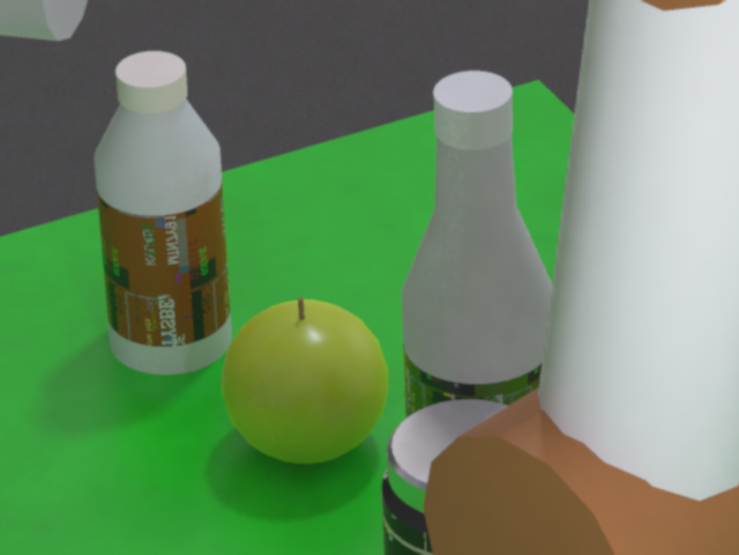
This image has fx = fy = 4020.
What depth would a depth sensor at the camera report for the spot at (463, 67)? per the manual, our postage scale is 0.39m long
3.61m

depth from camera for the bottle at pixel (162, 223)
1.74m

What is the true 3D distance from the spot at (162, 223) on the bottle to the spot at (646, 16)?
0.52m

